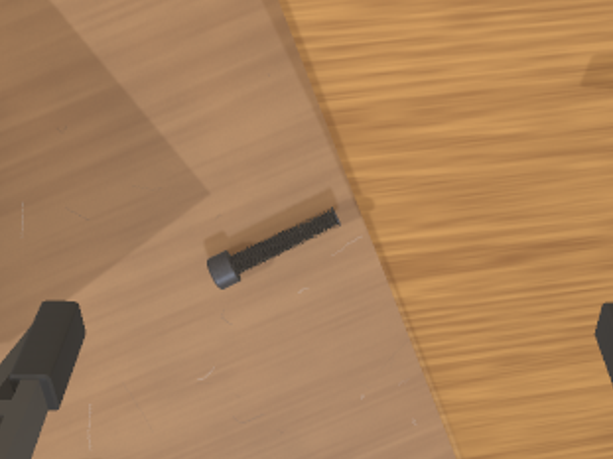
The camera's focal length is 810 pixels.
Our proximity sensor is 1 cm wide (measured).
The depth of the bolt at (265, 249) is 28.6 cm.
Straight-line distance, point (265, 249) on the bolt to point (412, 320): 6.9 cm.
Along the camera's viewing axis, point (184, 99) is 27.4 cm out.
